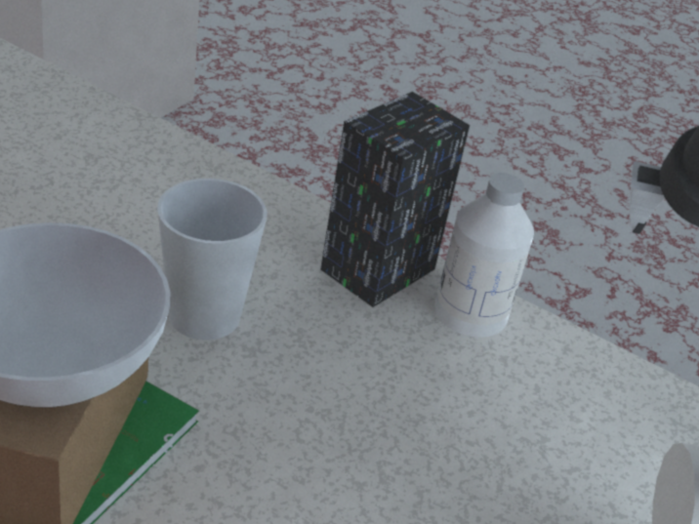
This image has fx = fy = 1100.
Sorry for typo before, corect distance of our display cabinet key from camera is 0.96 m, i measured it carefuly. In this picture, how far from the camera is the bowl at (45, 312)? That's 0.782 m.
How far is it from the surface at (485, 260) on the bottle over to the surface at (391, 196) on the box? Just about 0.096 m.
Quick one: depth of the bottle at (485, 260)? 0.931 m, roughly.
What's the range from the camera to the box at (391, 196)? The camera is 0.921 m from the box at (391, 196).
